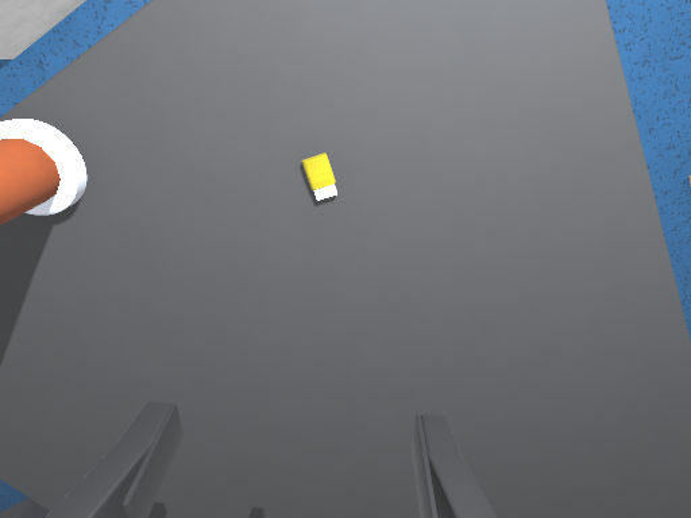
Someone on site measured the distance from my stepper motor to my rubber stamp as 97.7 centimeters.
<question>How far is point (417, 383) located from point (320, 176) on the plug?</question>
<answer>31.1 centimeters</answer>
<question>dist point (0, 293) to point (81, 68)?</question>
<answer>27.8 centimeters</answer>
